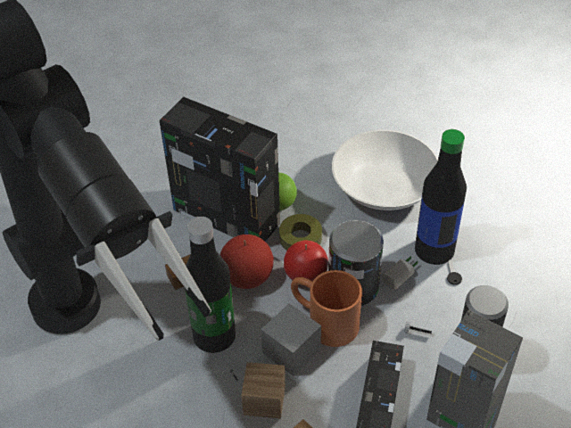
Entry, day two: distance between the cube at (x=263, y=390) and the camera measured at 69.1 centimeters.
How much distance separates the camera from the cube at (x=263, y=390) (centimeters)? 69.1 centimeters
